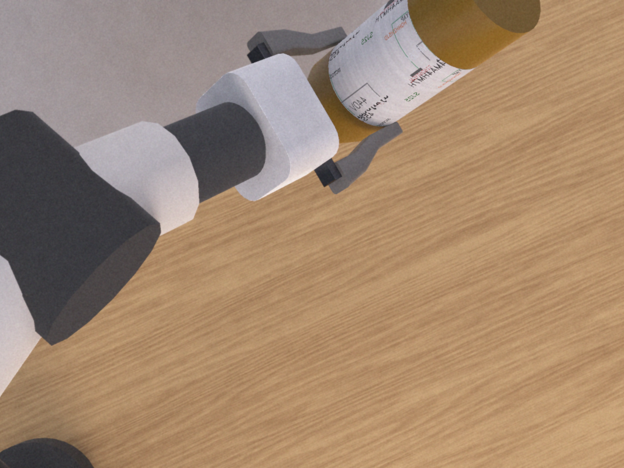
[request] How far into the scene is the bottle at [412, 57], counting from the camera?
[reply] 18.9 inches
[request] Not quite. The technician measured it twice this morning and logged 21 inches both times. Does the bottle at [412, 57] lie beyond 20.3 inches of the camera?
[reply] Yes
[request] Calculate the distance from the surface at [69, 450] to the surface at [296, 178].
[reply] 14.5 inches
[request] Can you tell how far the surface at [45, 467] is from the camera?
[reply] 29.4 inches
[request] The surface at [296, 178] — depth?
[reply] 21.6 inches
